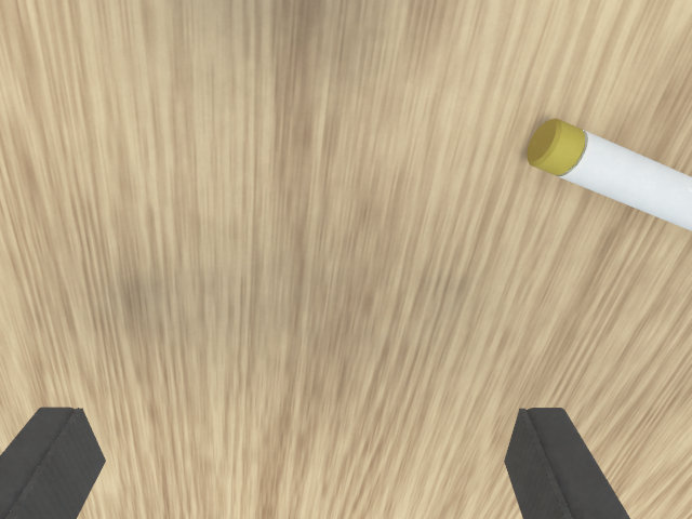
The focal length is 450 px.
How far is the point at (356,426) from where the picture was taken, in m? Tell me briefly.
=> The depth of the point at (356,426) is 0.196 metres.
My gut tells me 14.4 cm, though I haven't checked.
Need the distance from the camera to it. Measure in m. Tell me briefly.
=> In camera coordinates, the point at (356,426) has a depth of 0.196 metres.
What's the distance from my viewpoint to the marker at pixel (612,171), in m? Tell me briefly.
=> The distance from the camera to the marker at pixel (612,171) is 0.123 metres.
